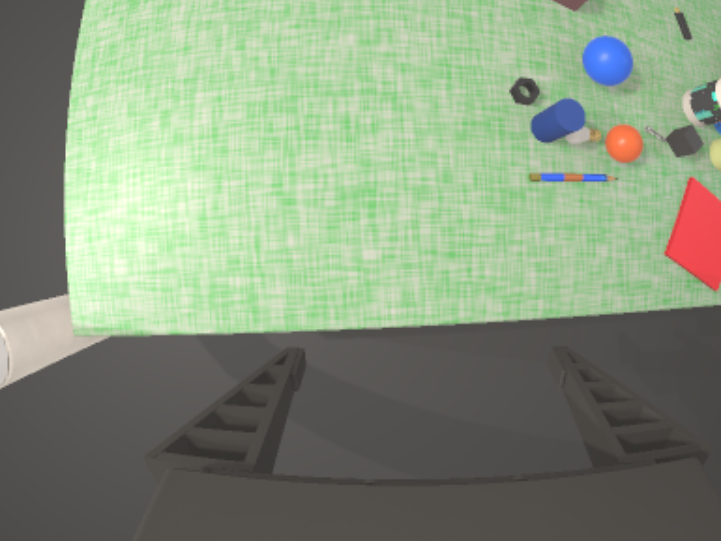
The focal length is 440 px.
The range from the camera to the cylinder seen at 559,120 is 36 cm.
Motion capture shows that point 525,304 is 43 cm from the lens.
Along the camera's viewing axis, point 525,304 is 43 cm out.
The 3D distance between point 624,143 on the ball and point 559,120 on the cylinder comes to 9 cm.
